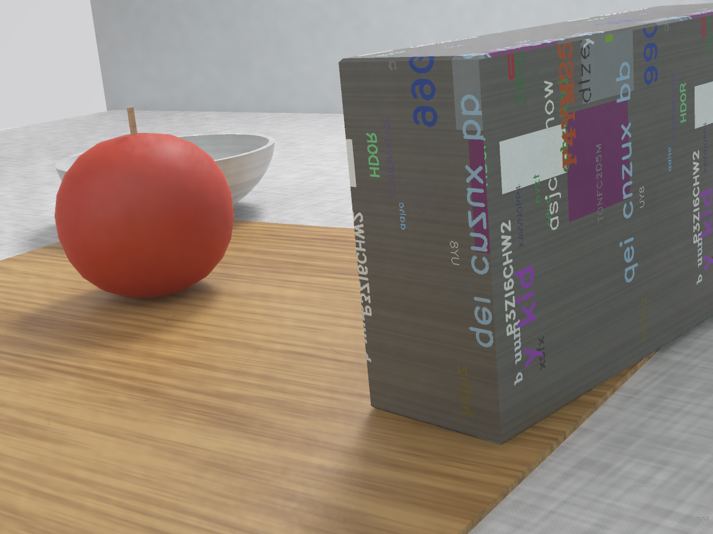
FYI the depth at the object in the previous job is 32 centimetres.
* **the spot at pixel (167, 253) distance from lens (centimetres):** 37
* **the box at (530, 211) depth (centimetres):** 24
